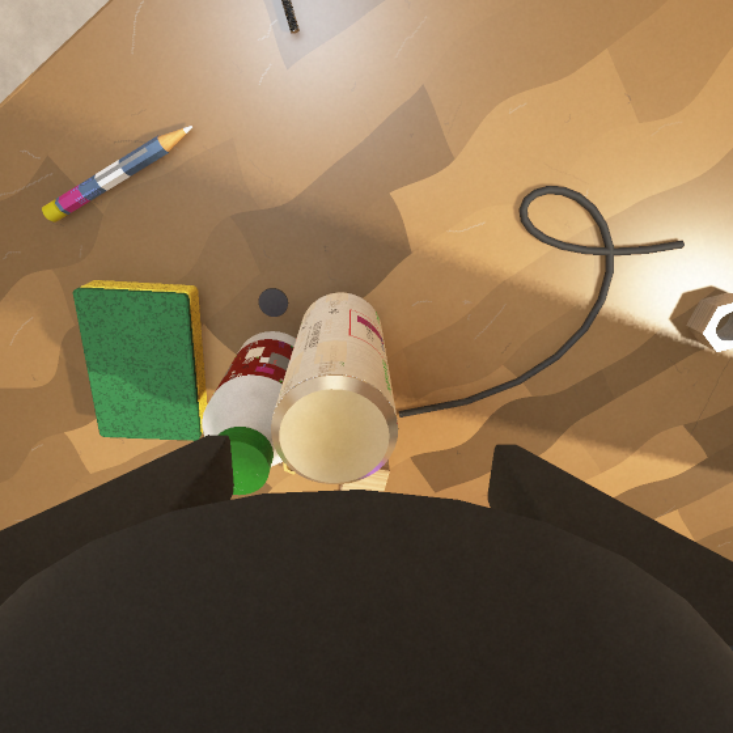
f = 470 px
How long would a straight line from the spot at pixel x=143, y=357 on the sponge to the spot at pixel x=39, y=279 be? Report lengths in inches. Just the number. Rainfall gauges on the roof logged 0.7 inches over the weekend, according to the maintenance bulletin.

3.3

